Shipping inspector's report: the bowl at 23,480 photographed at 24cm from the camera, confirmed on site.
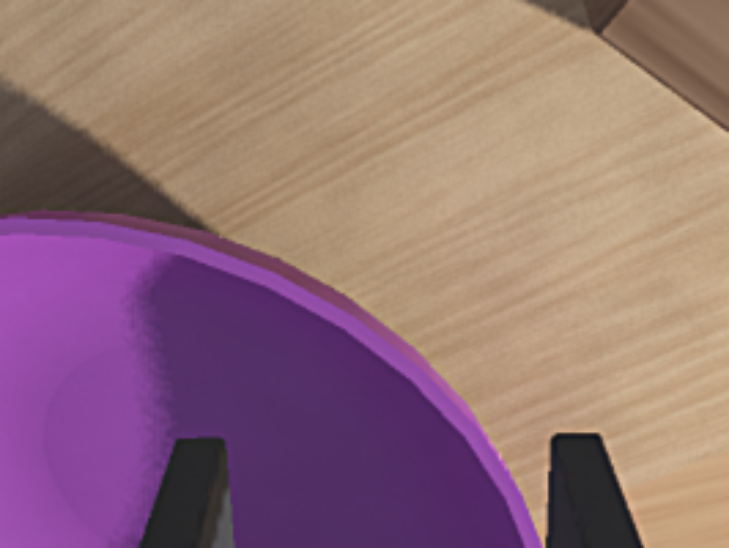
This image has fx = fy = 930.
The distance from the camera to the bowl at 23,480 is 24cm.
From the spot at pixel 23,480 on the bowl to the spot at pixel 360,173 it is 12cm.
